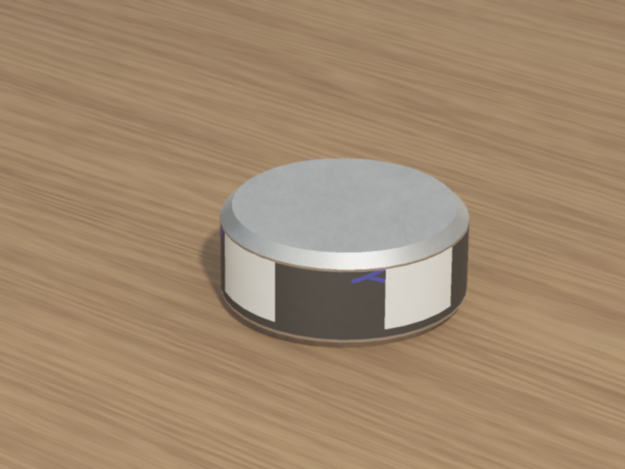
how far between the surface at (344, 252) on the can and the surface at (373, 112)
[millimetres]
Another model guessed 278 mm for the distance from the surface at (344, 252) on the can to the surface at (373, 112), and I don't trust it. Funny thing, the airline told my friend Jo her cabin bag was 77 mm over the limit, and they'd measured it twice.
Roughly 206 mm.
